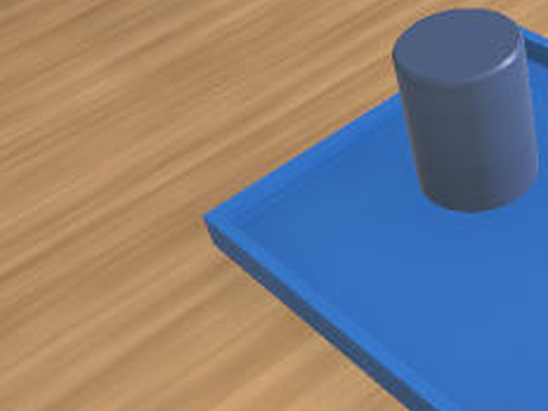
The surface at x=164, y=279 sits 313 mm from the camera.
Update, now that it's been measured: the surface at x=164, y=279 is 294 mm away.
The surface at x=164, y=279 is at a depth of 294 mm.
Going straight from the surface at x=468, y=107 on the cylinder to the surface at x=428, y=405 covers 69 mm.
